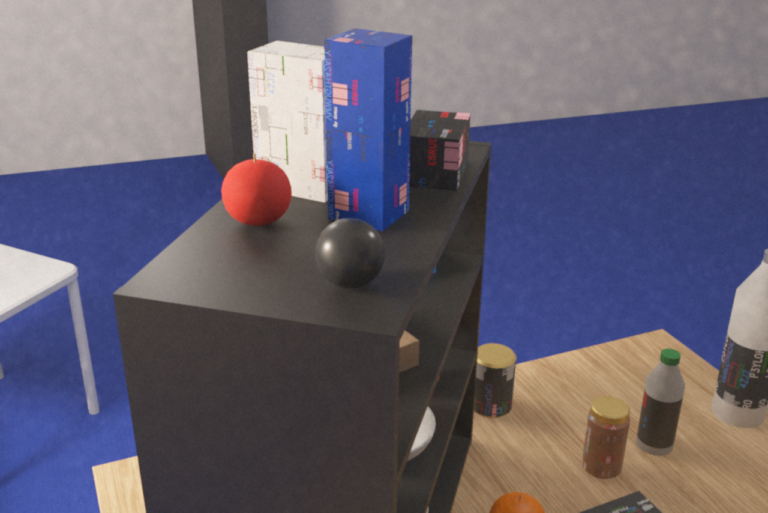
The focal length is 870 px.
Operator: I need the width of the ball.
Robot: 65 millimeters
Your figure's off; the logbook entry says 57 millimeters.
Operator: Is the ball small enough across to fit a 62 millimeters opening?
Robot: yes
